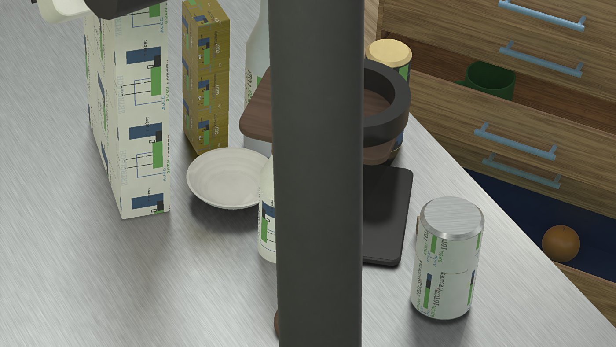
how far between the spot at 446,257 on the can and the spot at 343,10 I get 0.57 m.
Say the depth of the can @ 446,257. It's about 1.6 m away.
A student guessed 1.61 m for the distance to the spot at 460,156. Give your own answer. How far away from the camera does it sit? 2.95 m.
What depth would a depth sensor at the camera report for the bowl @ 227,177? Approximately 1.82 m.
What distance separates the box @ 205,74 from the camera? 1.78 m.
